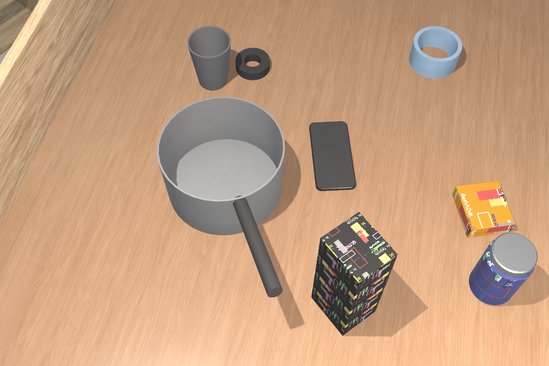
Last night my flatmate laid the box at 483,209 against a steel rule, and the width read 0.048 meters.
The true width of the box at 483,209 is 0.048 meters.
